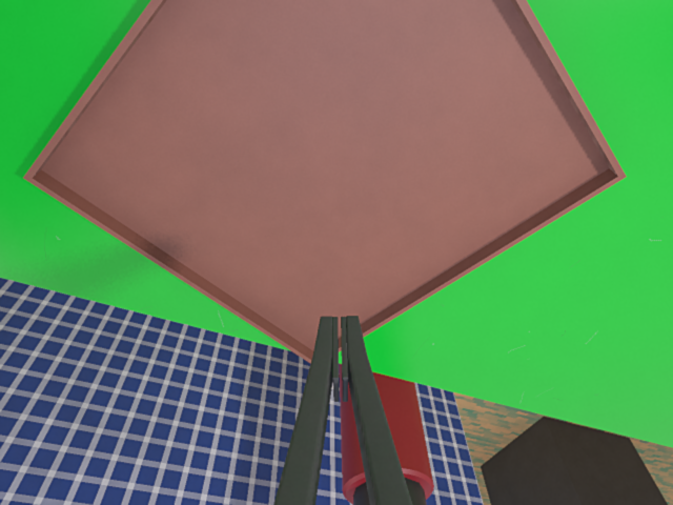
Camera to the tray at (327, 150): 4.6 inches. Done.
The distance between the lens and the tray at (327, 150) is 4.6 inches.
